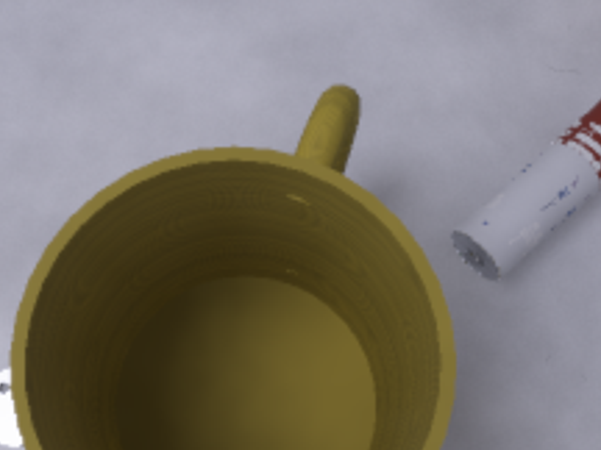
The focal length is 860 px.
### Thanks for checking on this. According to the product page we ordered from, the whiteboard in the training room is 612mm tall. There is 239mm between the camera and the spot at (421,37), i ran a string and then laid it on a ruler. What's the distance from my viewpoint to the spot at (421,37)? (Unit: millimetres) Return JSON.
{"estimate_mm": 239}

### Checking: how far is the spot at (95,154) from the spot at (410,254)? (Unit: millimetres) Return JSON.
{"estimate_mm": 118}

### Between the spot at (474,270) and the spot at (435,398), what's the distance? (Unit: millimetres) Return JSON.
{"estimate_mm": 94}

